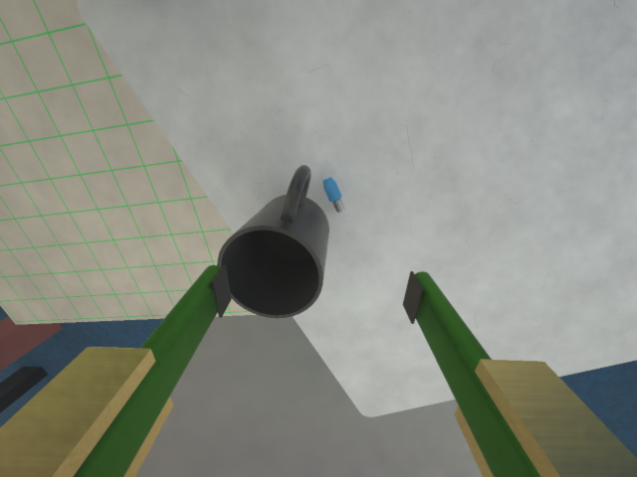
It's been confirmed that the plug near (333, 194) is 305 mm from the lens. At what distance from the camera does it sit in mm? 305 mm
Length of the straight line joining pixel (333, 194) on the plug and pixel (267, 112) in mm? 131 mm
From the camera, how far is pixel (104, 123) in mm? 317 mm
